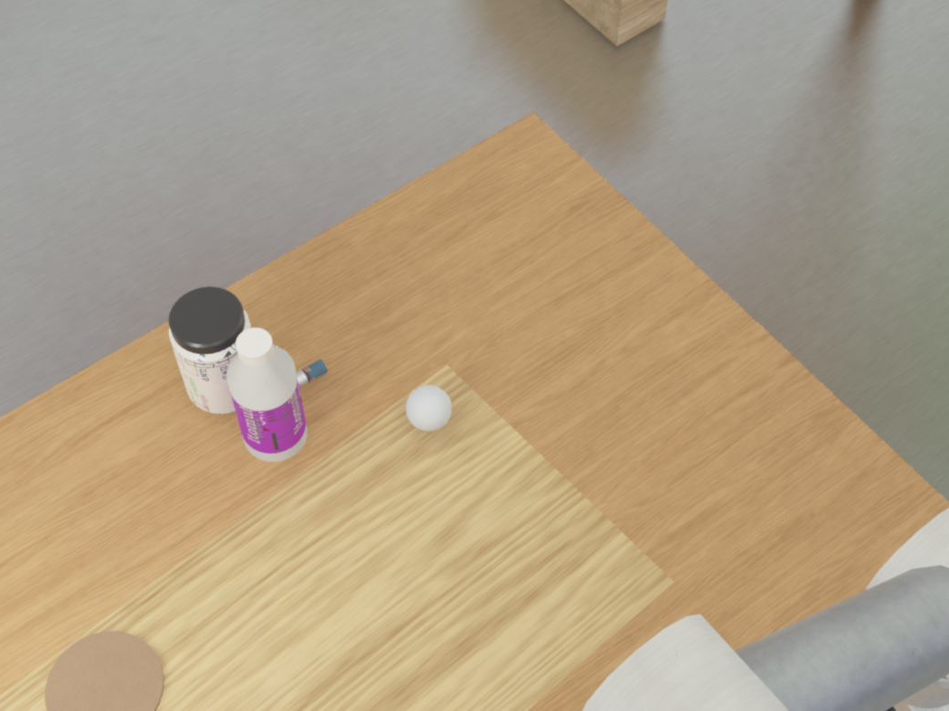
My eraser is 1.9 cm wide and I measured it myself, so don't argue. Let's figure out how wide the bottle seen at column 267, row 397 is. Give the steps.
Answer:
Distance from the camera ≈ 119.7 cm
Opposite edges: (232, 401), (298, 387)
Size in the image = √((298 - 232)² + (401 - 387)²) = 67 px
Focal length ≈ 1390 px
Real size = distance from the camera · size in the image / focal length = 119.7 · 67 / 1390 = 5.8 cm
